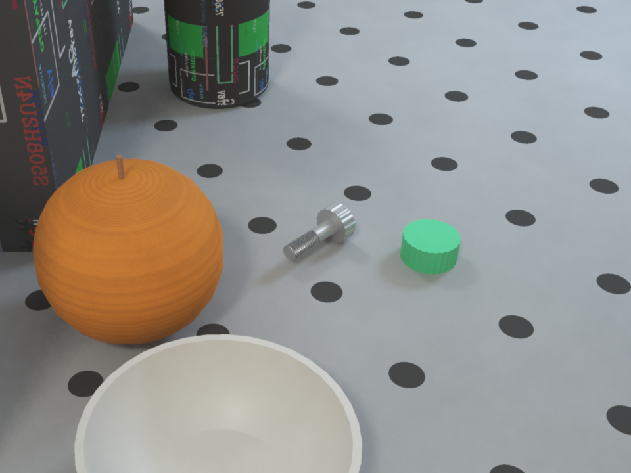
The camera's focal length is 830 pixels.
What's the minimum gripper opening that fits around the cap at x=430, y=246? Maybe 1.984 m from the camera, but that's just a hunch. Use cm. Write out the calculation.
Depth ≈ 39.1 cm
Edge pixels: (402, 242), (458, 251)
Span in pixels = √((458 − 402)² + (251 − 242)²) = 57 px
Real span = depth × span in pixels / focal length = 39.1 × 57 / 830 = 2.7 cm
